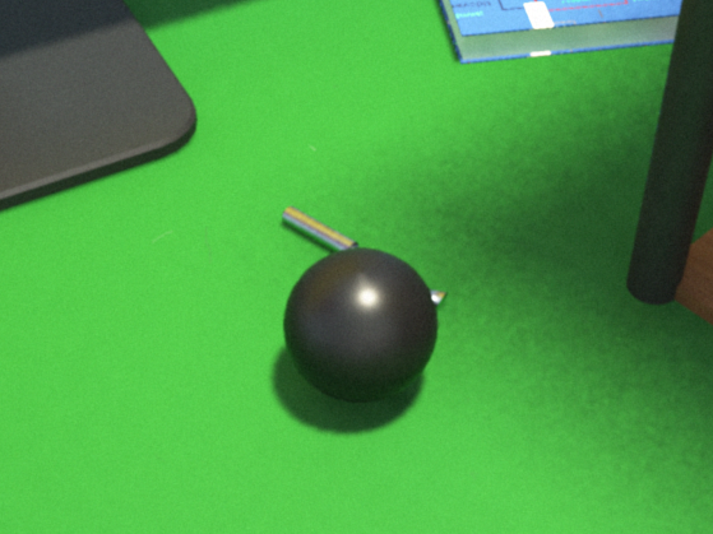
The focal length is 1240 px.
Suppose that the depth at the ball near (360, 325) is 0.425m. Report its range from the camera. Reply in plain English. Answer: The camera depth at the ball near (360, 325) is 0.425m.
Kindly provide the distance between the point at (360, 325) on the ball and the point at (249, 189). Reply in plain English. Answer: A string stretched from the point at (360, 325) on the ball to the point at (249, 189) would measure 0.144m.
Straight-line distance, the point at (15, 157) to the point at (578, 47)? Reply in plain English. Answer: Measured point to point, the point at (15, 157) and the point at (578, 47) are 0.277m apart.
